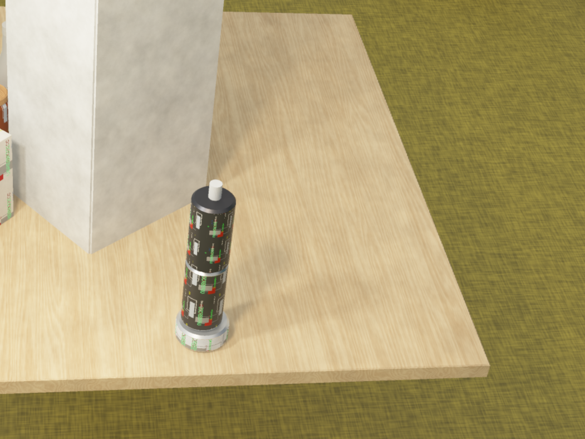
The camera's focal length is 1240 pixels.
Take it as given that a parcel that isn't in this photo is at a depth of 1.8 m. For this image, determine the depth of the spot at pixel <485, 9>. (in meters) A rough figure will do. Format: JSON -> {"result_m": 4.4}
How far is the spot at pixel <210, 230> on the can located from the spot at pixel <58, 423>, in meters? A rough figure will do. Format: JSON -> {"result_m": 1}
